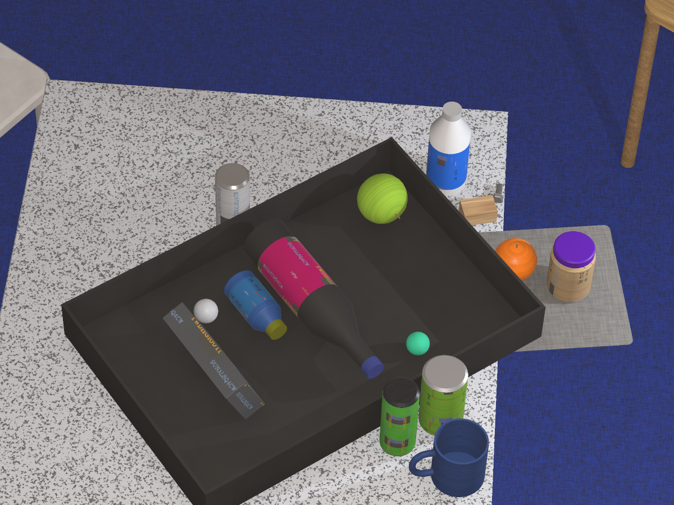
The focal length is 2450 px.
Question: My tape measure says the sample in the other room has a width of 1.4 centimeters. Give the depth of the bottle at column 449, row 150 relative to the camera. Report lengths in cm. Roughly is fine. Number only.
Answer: 379

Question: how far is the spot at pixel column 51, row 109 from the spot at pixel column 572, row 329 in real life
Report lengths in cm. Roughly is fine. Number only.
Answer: 93

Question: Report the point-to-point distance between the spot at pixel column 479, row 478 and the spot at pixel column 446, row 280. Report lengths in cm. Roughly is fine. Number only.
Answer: 38

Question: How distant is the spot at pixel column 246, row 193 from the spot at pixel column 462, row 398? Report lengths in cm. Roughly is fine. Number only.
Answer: 48

